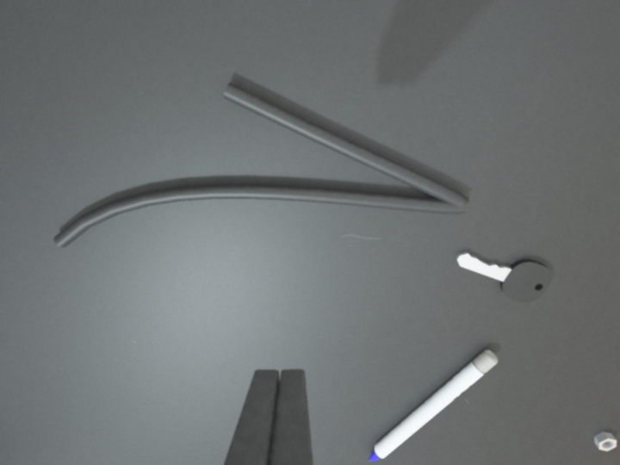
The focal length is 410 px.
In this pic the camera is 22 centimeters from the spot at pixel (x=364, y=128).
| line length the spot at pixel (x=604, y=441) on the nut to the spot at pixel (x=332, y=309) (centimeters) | 23.4 |
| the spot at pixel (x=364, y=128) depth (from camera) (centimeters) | 22 |
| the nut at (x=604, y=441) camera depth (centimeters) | 30.8 |
